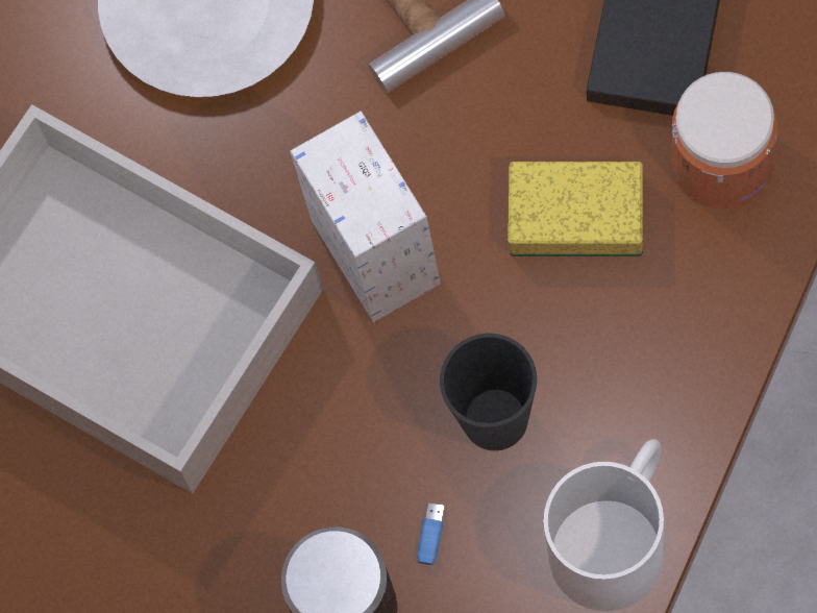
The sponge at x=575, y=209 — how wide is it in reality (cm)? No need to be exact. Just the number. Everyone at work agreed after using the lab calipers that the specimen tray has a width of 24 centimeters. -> 7
